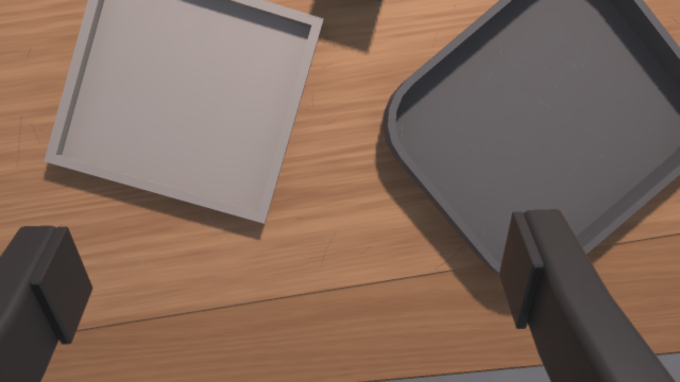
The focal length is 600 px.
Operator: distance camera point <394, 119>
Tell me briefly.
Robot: The depth of point <394, 119> is 30.7 cm.
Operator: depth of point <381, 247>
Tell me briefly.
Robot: Point <381, 247> is at a depth of 33.1 cm.
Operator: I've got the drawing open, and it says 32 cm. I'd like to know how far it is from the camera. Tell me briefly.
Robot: Point <381, 247> has a depth from the camera of 32 cm.
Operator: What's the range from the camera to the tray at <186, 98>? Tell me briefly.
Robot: The range from the camera to the tray at <186, 98> is 30.7 cm.
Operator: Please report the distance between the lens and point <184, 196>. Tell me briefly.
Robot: The depth of point <184, 196> is 30.2 cm.
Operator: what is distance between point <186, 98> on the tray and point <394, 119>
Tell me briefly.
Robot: Point <186, 98> on the tray and point <394, 119> are 10.7 cm apart.
